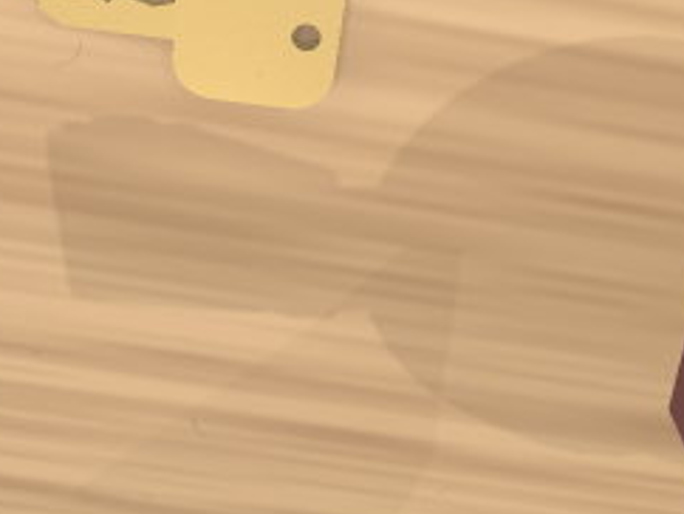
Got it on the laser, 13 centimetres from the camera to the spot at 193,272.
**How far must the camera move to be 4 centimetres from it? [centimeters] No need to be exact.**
9

